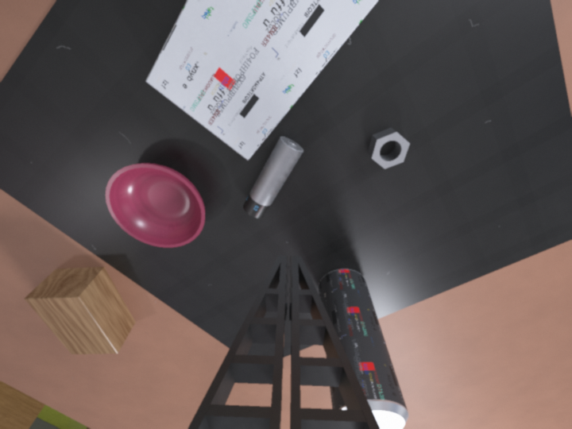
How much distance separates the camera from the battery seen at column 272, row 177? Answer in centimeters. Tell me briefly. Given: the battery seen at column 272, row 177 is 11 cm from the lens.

The answer is 11 cm.

